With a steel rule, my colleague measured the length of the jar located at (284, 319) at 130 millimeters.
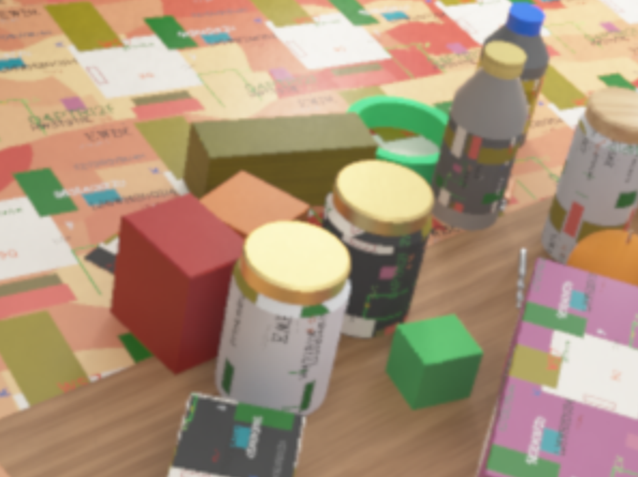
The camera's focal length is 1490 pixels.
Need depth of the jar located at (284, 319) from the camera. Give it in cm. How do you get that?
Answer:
Actual span = 13.0 cm (as stated)
Opposite edges: (267, 407), (302, 223)
Span in pixels = sqrt((302 - 267)**2 + (407 - 223)**2) = 187 px
Depth = focal length * actual span / span in pixels = 1490 * 13.0 / 187 = 103.6 cm
